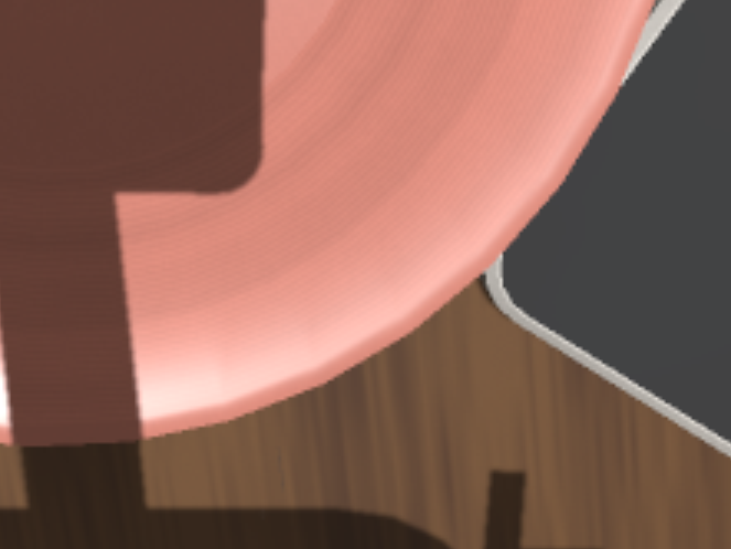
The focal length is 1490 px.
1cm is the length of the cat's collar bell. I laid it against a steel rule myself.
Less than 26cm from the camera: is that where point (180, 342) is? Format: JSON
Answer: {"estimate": true}
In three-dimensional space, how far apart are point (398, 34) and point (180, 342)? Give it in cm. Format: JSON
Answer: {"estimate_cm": 5}
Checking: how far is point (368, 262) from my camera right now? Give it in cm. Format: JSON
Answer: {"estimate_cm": 20}
